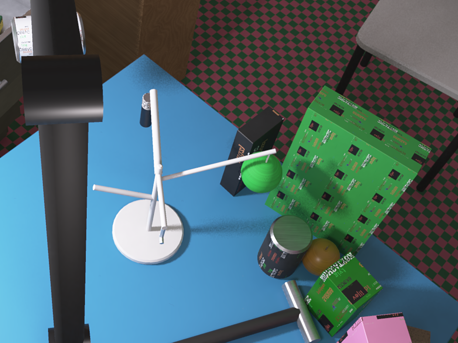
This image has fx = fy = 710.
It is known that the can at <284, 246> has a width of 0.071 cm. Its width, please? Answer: I think there's been a mix-up: it looks like 0.071 metres, not 0.071 cm.
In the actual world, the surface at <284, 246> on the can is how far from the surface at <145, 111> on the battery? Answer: around 0.321 metres
